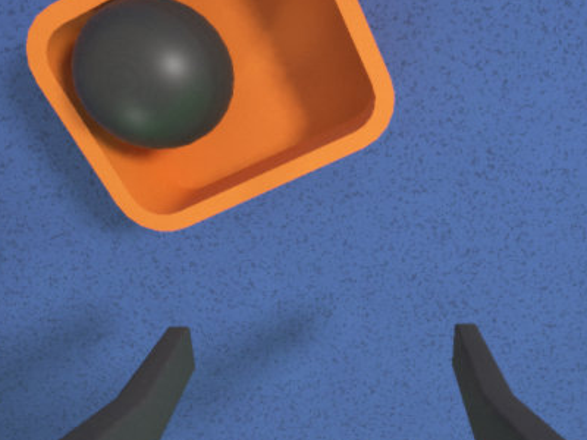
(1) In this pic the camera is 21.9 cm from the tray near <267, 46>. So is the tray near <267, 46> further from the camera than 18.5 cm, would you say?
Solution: yes
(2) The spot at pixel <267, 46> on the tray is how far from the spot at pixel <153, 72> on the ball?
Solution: 6.7 cm
